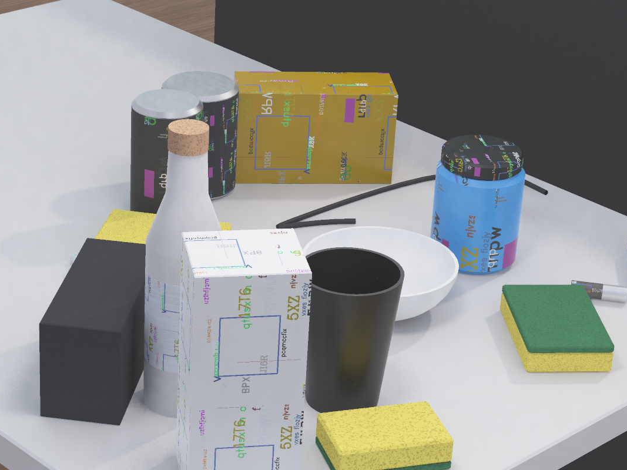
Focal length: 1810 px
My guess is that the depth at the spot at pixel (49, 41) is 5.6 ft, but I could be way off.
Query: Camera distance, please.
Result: 7 ft
